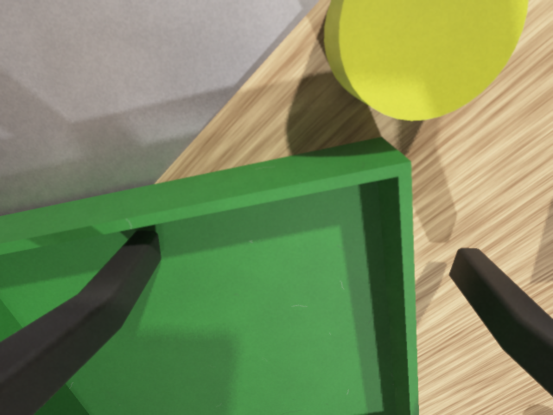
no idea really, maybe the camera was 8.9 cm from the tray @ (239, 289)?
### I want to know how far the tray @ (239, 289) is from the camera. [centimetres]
11

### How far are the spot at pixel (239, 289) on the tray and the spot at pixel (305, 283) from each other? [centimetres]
2.2

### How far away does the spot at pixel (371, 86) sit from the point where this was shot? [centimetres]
6.5

